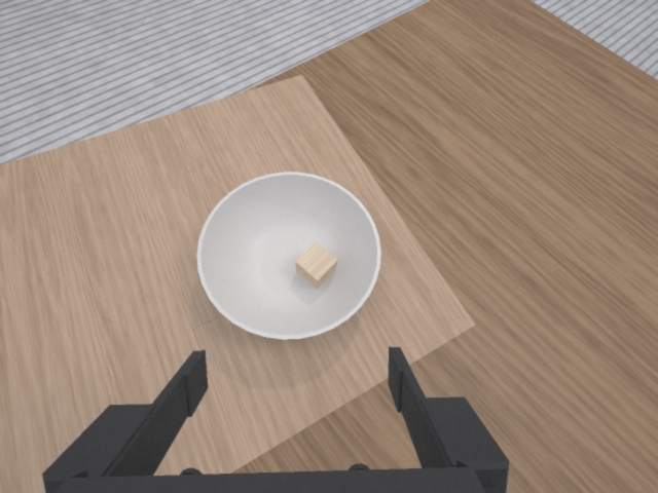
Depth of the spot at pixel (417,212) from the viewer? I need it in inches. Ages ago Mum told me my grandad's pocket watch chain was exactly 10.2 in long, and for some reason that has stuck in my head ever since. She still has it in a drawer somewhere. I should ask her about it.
14.6 in from the camera.
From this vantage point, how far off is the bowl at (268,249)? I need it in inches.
The depth is 13.1 in.
